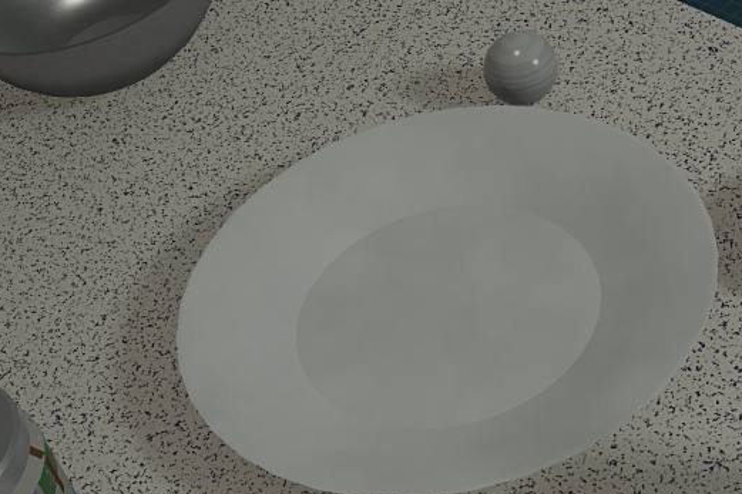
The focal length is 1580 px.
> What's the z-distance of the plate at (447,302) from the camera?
It's about 75.7 centimetres away.
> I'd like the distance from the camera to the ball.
Maybe 82.3 centimetres.
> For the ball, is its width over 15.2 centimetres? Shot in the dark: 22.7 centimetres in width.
No
